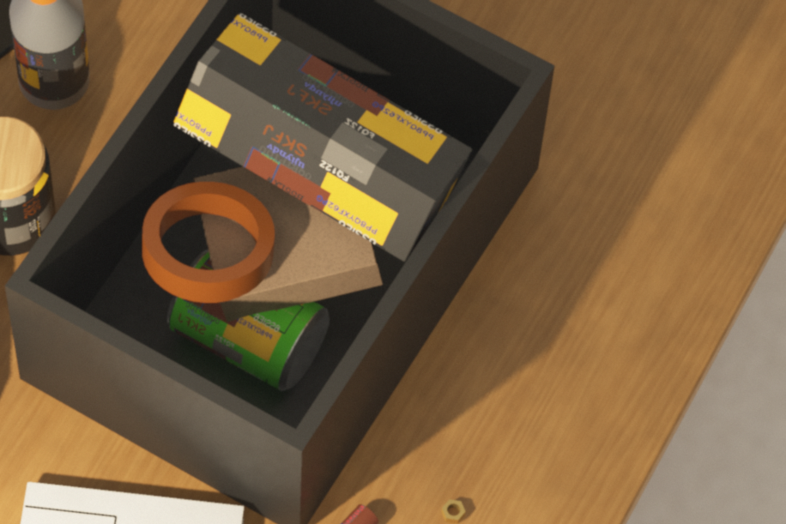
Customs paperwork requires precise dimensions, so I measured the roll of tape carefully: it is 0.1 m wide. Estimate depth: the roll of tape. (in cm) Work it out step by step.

Physical size ≈ 10.0 cm (your figure)
Edge pixels: (142, 242), (274, 242)
Size in pixels = 274 − 142 = 132 px
Focal length ≈ 3310 px
Depth = focal length × physical size ÷ size in pixels = 3310 × 10.0 ÷ 132 = 250.8 cm
